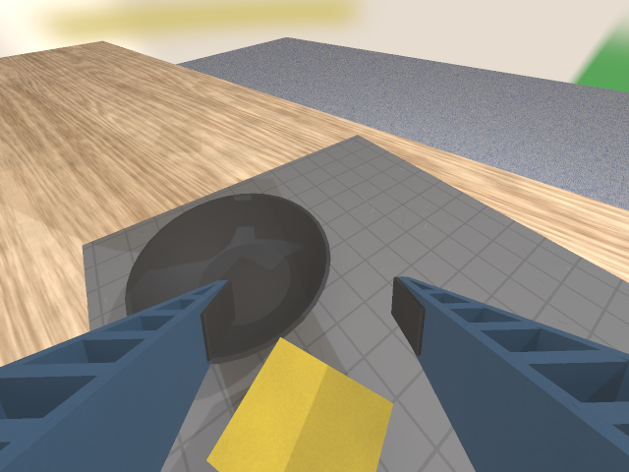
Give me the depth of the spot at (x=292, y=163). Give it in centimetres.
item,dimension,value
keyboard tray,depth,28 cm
approx. 31.4 cm
